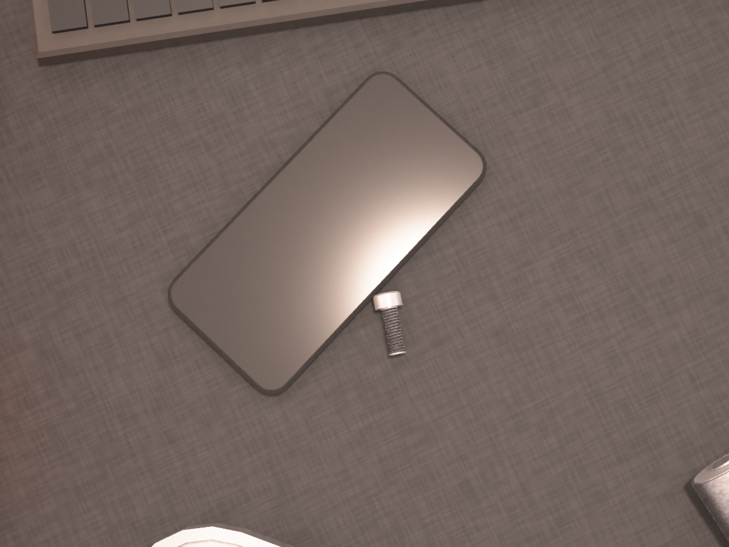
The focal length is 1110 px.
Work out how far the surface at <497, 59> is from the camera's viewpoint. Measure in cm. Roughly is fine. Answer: 51 centimetres
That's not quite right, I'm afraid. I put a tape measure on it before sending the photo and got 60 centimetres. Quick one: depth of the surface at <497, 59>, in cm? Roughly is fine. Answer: 60 centimetres
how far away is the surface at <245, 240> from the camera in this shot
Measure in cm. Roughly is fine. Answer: 58 centimetres
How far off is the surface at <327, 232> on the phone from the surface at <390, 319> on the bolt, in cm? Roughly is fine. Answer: 6 centimetres
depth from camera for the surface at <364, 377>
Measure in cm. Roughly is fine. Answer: 58 centimetres
